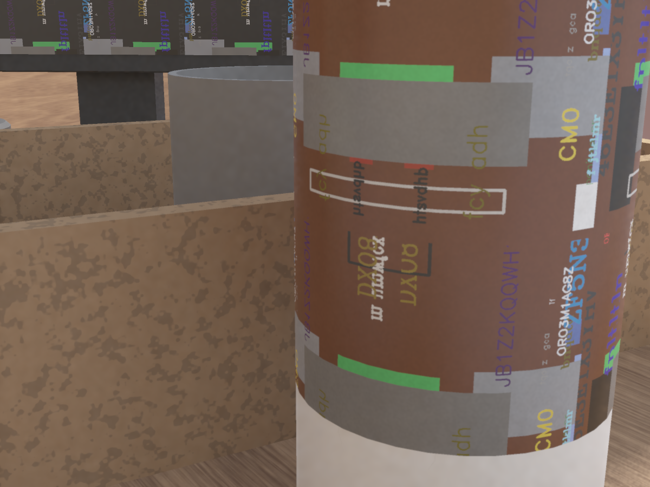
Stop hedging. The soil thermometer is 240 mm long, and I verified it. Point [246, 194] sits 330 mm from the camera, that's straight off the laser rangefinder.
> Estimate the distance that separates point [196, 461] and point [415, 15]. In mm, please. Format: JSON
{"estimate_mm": 177}
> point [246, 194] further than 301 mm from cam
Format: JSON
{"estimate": true}
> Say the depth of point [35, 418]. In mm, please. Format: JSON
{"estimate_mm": 247}
